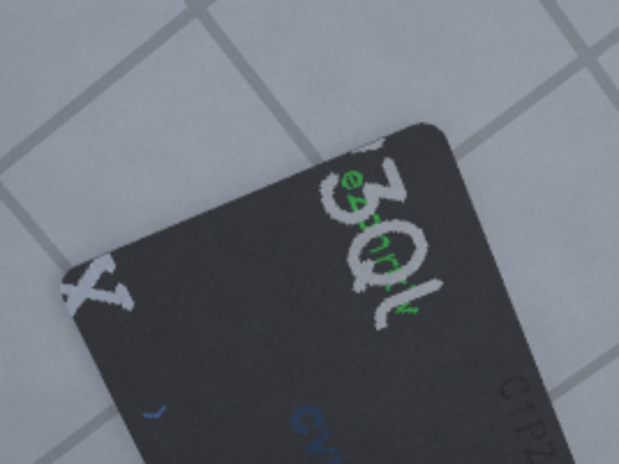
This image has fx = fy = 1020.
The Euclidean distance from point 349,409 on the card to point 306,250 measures 2cm.
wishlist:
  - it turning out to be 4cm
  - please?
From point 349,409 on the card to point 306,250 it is 2cm.
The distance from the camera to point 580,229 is 13cm.
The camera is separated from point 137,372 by 14cm.
